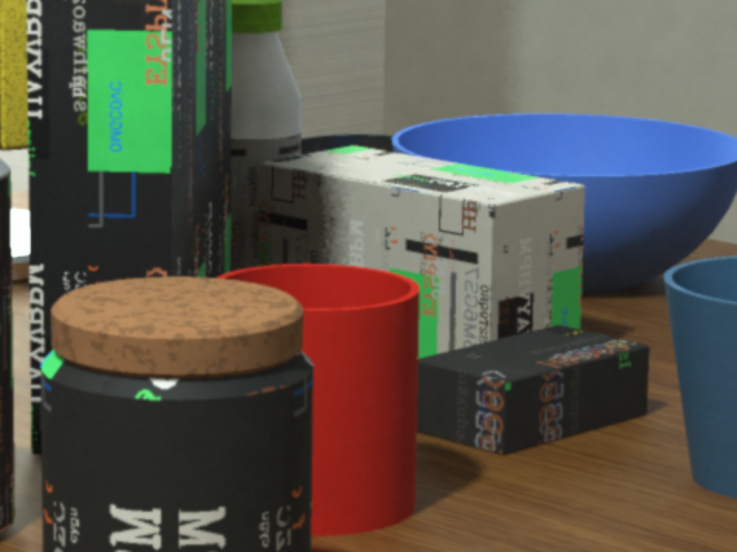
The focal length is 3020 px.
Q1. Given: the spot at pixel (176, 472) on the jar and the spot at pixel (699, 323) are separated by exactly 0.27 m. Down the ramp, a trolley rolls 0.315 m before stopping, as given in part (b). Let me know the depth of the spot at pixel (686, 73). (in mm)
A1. 4035 mm.

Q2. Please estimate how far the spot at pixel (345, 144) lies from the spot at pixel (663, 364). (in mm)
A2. 393 mm.

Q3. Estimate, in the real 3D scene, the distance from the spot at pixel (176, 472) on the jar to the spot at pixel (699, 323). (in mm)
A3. 270 mm.

